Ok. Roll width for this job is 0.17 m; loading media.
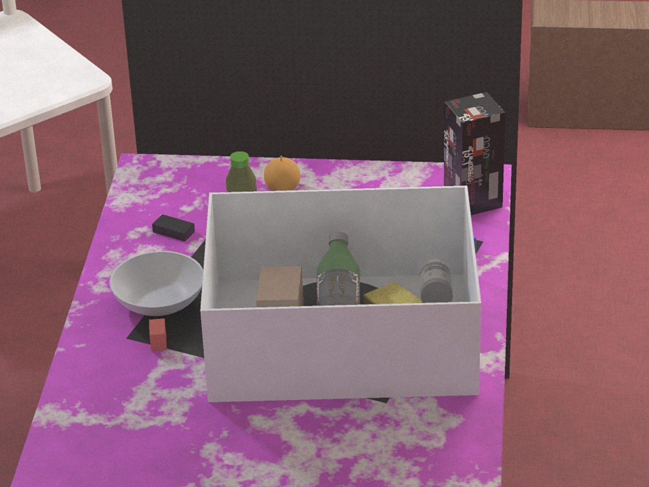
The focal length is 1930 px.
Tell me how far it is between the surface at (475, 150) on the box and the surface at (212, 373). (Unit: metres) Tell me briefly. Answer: They're about 0.63 m apart.
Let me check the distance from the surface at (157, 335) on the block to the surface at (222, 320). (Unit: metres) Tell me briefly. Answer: About 0.2 m.
